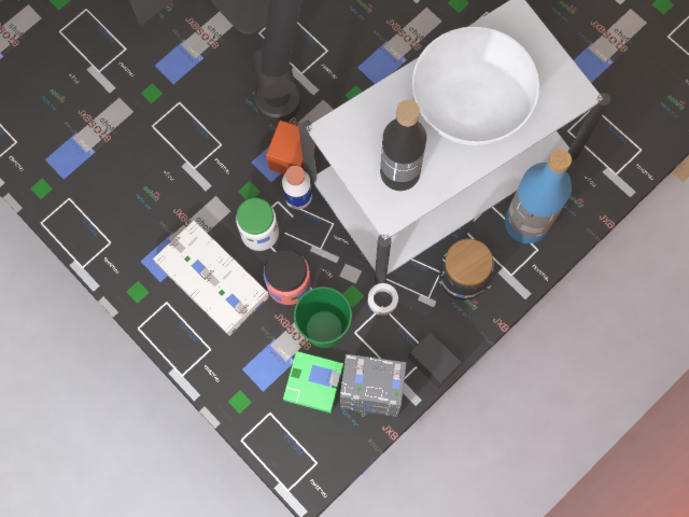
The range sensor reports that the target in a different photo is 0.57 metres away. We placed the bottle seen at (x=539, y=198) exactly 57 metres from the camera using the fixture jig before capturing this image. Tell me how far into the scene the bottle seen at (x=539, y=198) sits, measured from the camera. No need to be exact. It looks closer to 1.6 metres, so I'd double-check that 57 metres.
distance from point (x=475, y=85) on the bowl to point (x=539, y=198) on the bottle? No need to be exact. Around 0.2 metres.
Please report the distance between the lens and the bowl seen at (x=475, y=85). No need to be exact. Around 1.6 metres.
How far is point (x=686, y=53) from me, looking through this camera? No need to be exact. Around 1.9 metres.
